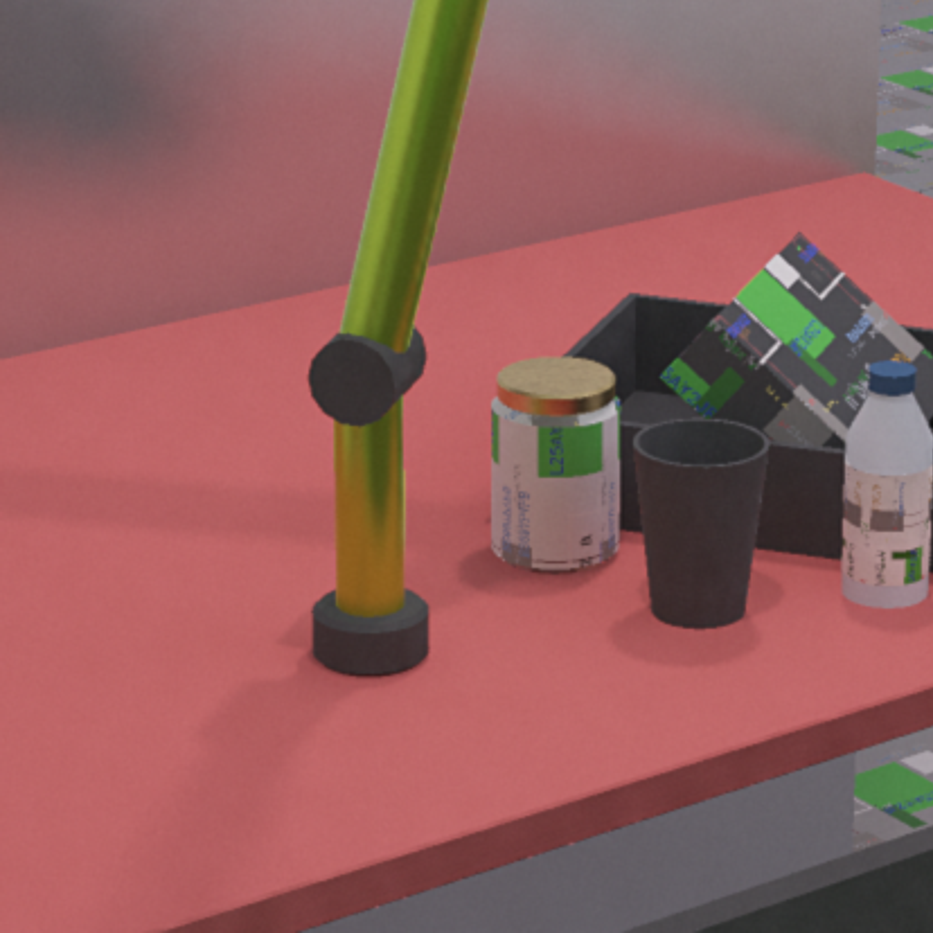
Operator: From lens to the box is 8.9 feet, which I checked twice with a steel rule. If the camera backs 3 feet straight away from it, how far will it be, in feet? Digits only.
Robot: 11.9
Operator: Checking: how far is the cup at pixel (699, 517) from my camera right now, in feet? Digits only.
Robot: 8.3
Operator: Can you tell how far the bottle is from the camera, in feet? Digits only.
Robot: 8.4
